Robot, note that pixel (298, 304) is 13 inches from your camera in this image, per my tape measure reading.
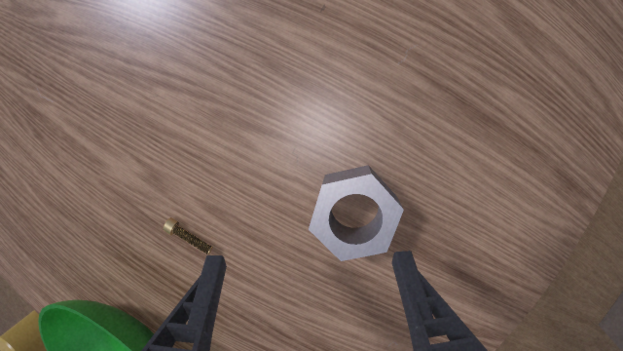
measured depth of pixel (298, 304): 13 inches
